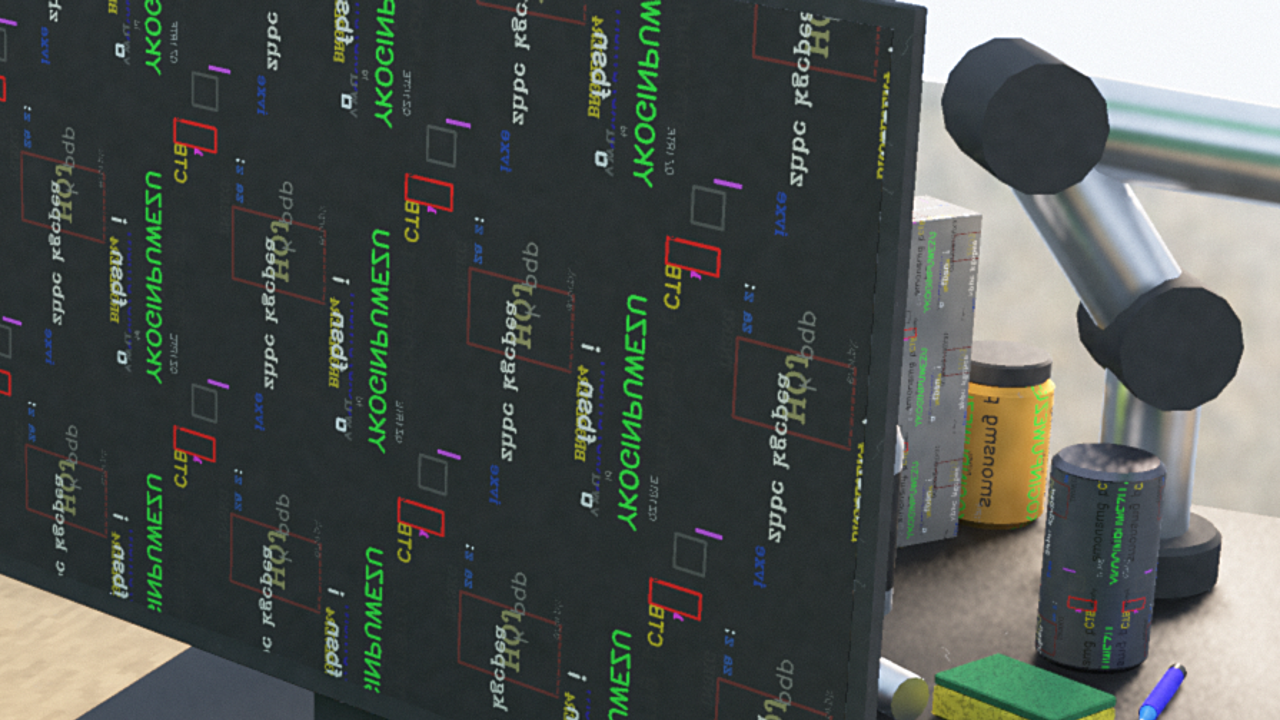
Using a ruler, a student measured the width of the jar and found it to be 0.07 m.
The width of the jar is 0.07 m.
